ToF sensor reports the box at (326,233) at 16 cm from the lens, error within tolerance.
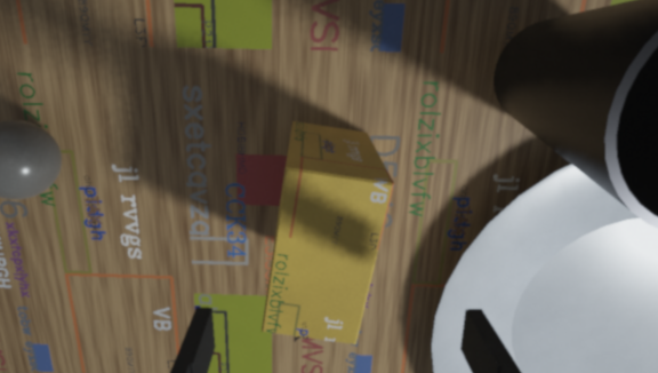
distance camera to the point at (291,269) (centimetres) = 16.5
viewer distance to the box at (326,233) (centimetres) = 16
